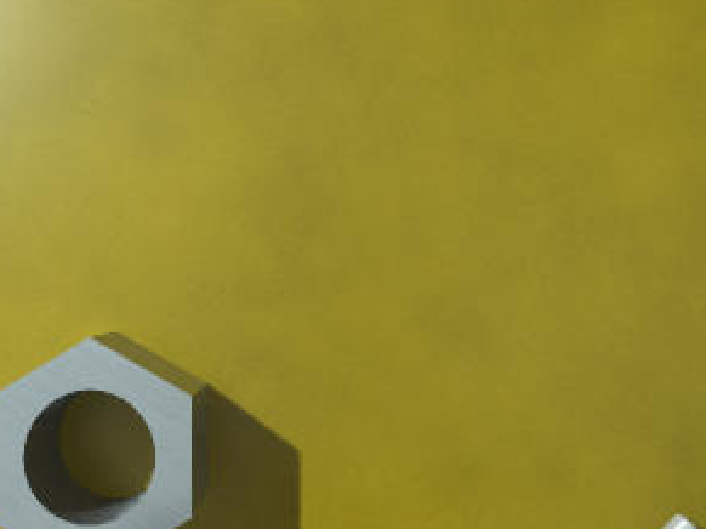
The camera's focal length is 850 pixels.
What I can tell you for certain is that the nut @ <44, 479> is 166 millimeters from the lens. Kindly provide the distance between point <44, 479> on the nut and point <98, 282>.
41 millimeters
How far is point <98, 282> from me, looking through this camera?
180 millimeters
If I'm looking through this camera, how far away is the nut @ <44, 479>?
166 millimeters
